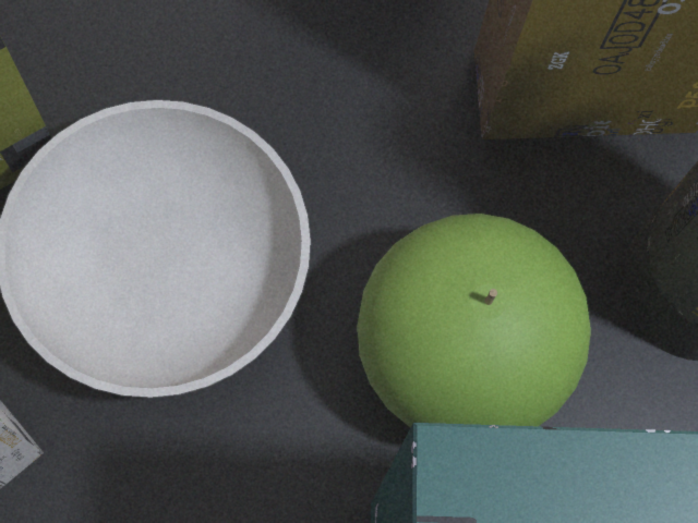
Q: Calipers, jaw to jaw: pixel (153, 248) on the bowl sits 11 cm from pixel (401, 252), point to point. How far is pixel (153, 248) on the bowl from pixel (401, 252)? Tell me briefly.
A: Measured point to point, pixel (153, 248) on the bowl and pixel (401, 252) are 11 cm apart.
